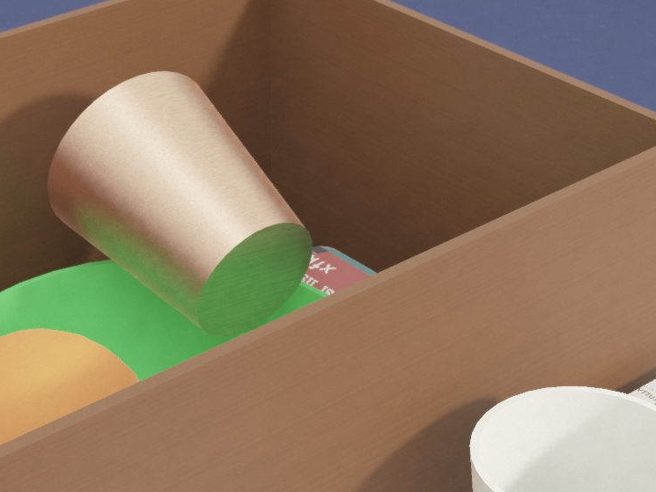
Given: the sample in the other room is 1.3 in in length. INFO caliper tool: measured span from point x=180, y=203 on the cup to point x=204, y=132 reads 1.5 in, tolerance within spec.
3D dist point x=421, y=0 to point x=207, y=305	90.8 in.
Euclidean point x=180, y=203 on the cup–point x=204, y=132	1.5 in.
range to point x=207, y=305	27.3 in.
